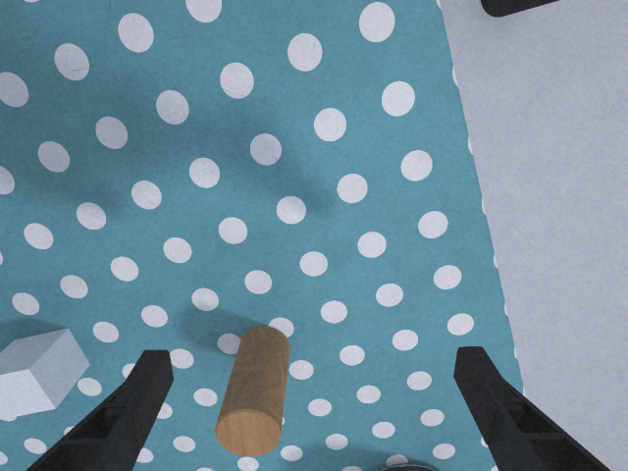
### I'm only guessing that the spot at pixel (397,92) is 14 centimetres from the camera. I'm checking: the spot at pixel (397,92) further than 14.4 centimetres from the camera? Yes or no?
Yes

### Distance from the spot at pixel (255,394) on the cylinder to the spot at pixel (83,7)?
20 centimetres

